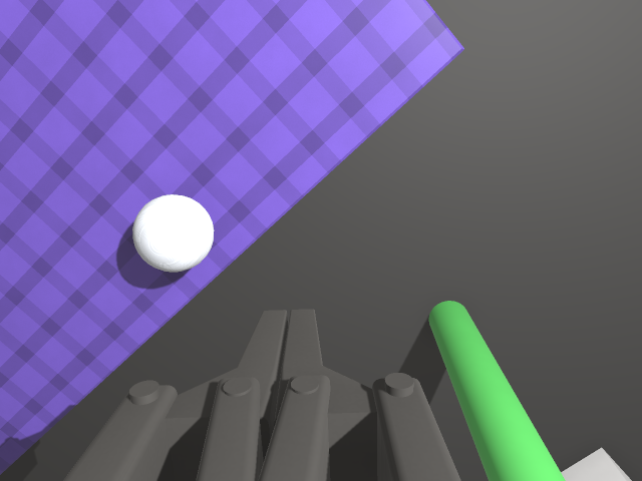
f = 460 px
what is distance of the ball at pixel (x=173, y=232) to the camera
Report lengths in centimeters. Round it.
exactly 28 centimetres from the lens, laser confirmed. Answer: 28 centimetres.
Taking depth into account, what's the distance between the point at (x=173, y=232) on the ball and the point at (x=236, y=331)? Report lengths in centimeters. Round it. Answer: 74 centimetres.
